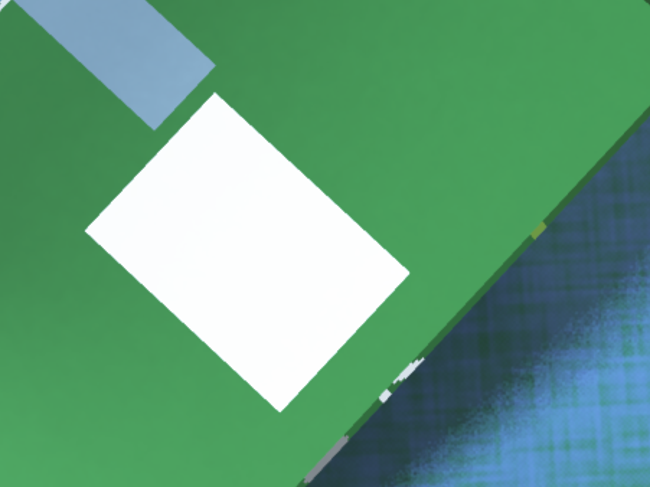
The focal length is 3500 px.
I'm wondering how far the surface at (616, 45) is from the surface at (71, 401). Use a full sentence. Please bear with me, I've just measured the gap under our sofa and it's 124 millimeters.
Going straight from the surface at (71, 401) to the surface at (616, 45) covers 73 millimeters.
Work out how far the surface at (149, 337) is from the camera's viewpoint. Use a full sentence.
The distance from the camera to the surface at (149, 337) is 387 millimeters.
